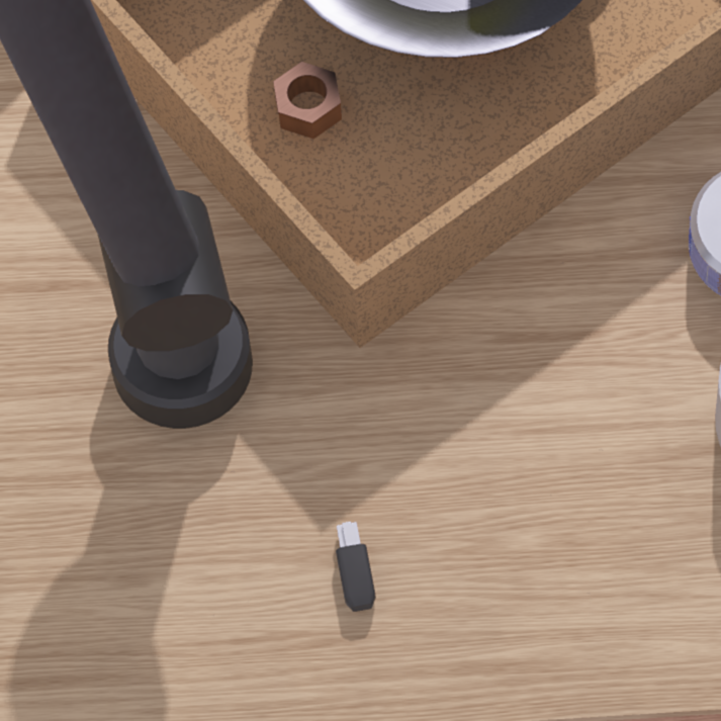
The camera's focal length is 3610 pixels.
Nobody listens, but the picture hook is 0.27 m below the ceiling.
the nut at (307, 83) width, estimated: 0.04 m.
